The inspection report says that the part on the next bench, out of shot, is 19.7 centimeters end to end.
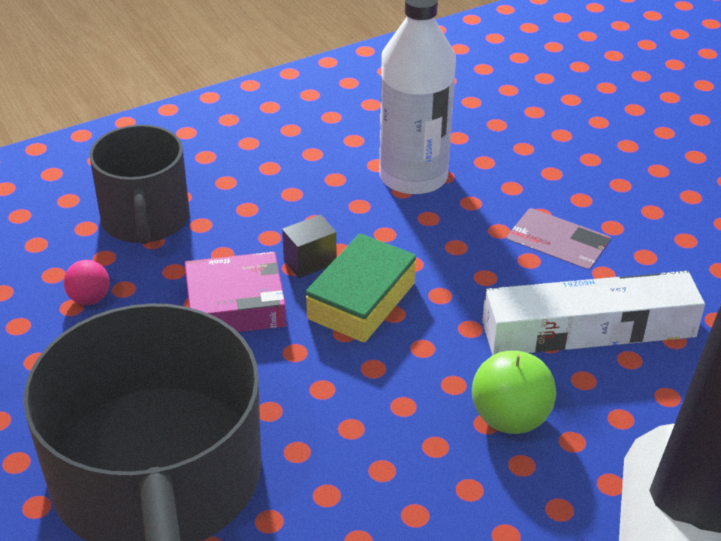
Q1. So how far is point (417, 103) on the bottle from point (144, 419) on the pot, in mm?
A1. Roughly 391 mm.

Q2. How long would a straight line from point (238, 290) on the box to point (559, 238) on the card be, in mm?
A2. Roughly 315 mm.

